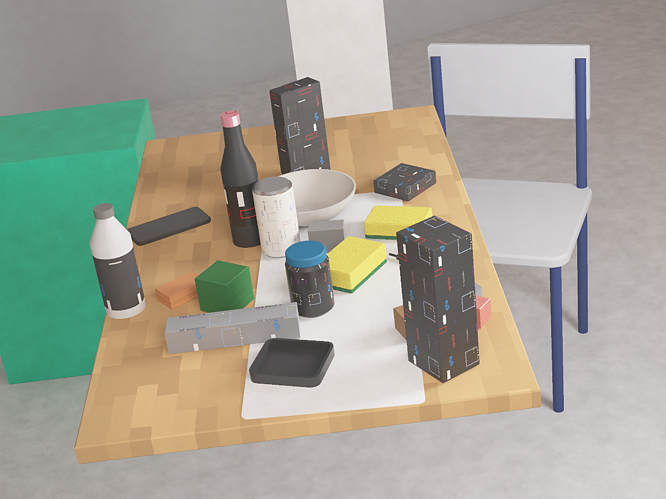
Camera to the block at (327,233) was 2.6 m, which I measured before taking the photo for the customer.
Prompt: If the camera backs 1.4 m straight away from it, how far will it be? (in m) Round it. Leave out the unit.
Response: 4

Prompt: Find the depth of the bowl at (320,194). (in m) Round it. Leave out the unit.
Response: 2.9

